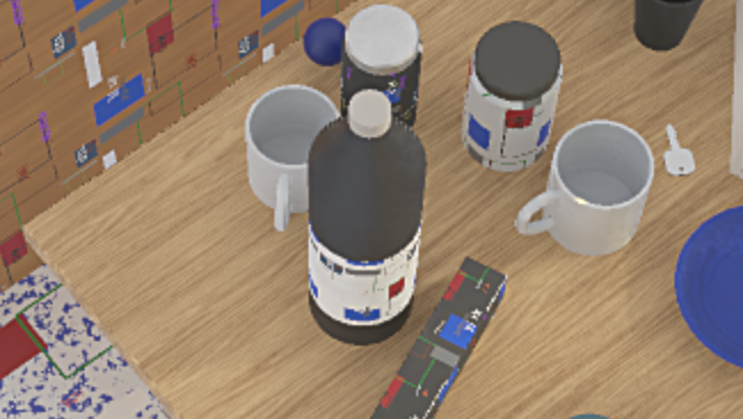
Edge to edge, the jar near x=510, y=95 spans 7 cm.
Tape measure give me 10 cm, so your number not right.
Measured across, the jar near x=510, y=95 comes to 10 cm.
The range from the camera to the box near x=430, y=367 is 228 cm.
